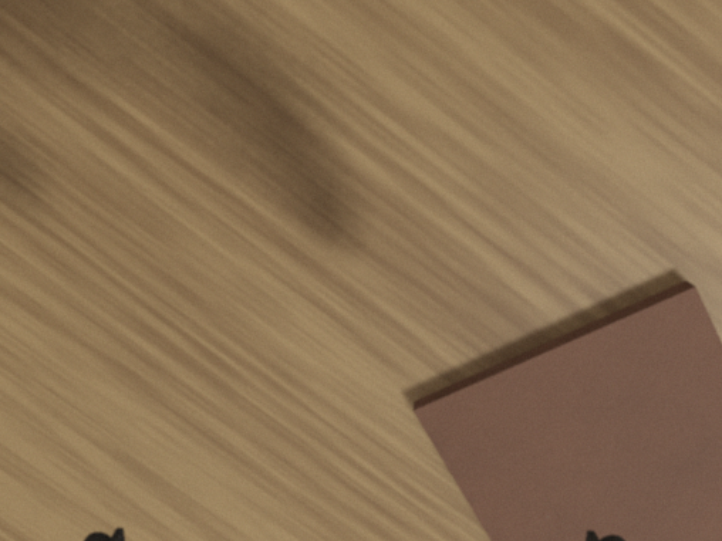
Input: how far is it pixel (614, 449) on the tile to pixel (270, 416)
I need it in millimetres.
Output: 137 mm
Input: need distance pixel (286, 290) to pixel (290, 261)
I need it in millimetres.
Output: 12 mm
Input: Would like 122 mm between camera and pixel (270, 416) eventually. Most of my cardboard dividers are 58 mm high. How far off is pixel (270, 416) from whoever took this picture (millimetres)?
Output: 243 mm
